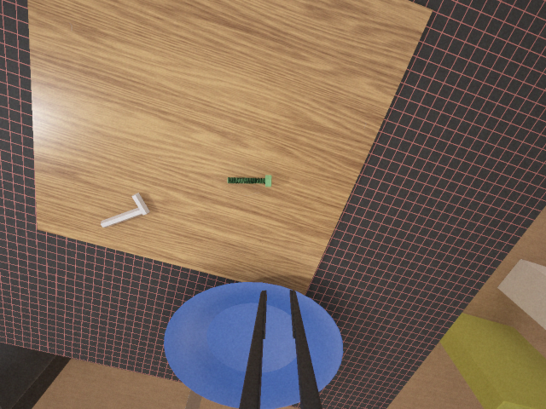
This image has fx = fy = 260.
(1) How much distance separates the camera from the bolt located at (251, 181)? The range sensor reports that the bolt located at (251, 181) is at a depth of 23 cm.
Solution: 23 cm.
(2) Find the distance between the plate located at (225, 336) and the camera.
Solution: 30.5 cm.
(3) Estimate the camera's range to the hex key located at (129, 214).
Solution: 24.4 cm.
